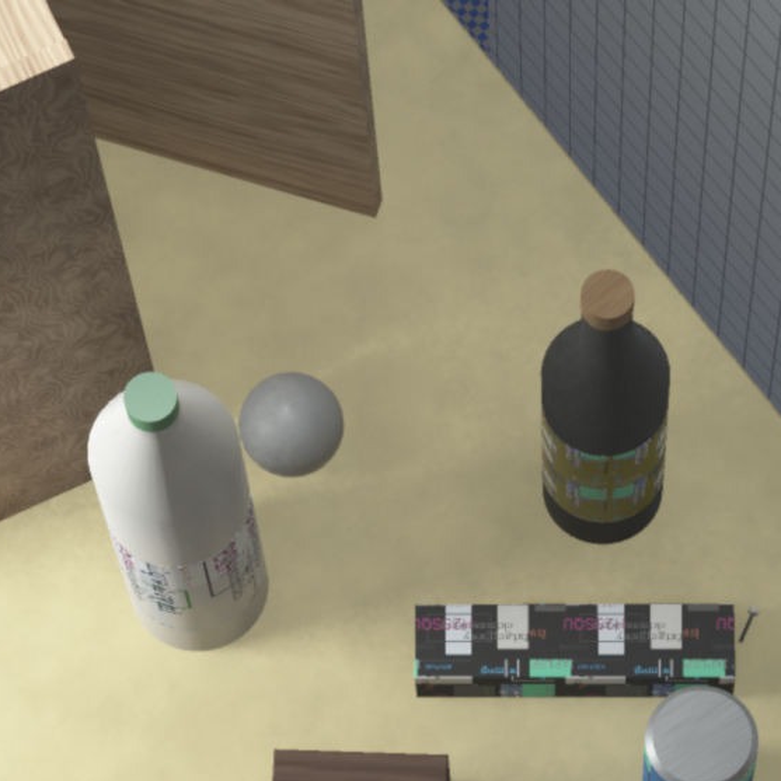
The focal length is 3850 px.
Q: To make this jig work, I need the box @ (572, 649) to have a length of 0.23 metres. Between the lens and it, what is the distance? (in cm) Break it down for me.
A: Real span ≈ 19.4 cm
Edges: (415, 650), (734, 650)
Span in the image = 734 − 415 = 319 px
Depth = focal length × real span / span in the image = 3850 × 19.4 / 319 = 234.1 cm
